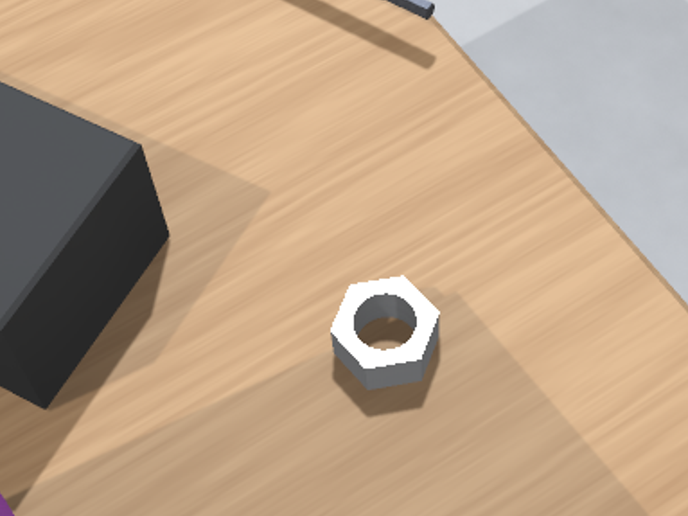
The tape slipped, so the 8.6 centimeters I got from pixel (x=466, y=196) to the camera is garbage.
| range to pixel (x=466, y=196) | 26.4 centimeters. |
